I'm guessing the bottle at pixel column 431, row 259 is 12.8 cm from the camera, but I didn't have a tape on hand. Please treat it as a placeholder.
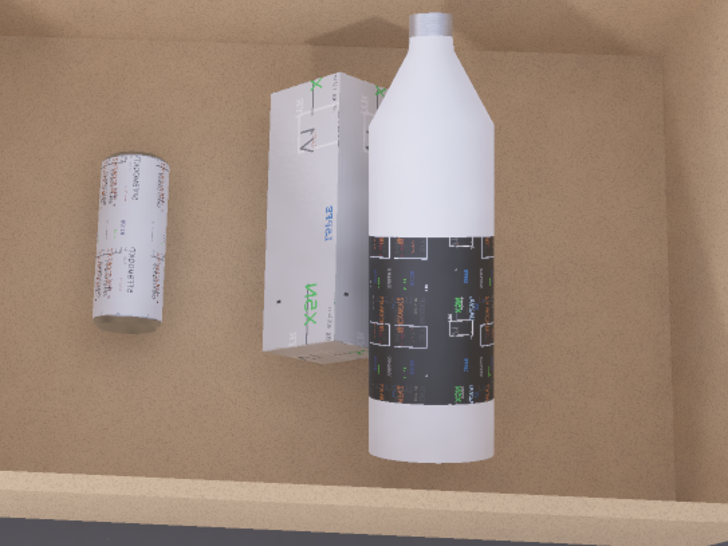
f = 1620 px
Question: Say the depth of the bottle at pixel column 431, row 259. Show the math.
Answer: Actual size ≈ 31.1 cm
Opposite edges: (431, 14), (431, 462)
Size in the image = 462 − 14 = 448 px
Distance = focal length × actual size / size in the image = 1620 × 31.1 / 448 = 112.5 cm
